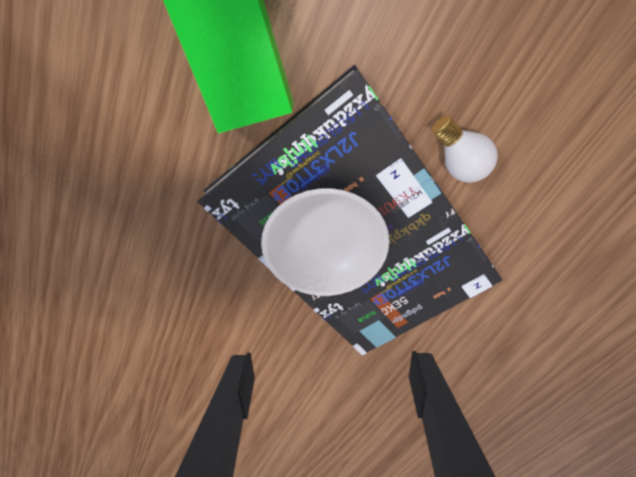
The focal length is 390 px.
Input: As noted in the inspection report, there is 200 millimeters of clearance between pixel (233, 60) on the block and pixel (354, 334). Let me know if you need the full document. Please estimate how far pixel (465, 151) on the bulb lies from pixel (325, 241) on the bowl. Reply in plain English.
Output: It comes to 95 millimeters.
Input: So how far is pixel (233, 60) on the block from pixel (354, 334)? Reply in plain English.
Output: According to the information above, 200 millimeters.
